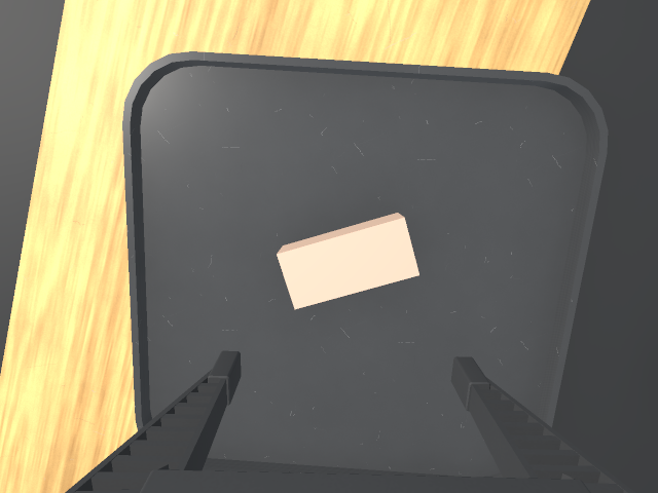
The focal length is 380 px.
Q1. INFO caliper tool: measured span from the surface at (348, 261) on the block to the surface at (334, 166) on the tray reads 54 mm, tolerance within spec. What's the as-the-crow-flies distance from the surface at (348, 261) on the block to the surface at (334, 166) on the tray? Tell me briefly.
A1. 54 mm

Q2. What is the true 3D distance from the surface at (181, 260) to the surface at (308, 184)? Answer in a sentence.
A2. It comes to 88 mm.

